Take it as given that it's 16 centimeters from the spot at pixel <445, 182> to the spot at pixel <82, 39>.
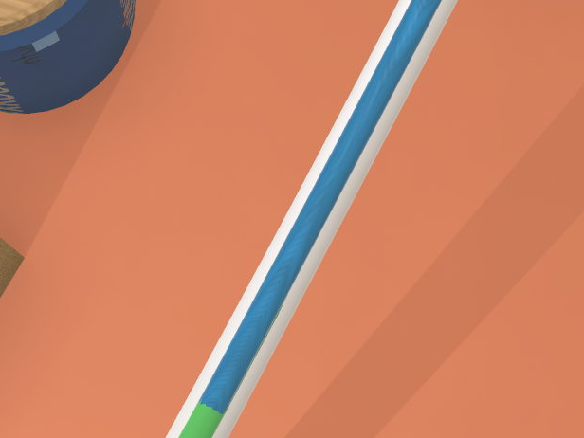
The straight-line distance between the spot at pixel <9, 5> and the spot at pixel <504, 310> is 23.5 centimeters.
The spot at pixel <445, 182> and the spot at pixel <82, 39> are 16 centimeters apart.
